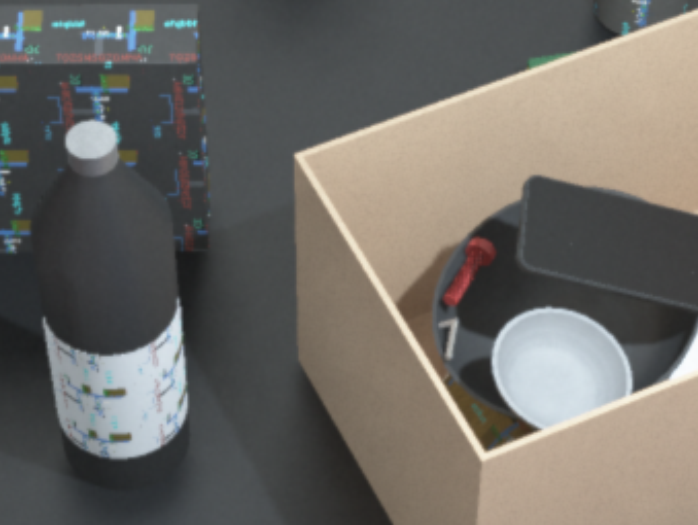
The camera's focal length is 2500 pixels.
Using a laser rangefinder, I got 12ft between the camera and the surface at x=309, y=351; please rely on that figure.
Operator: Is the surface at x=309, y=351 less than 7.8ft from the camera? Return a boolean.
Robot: False
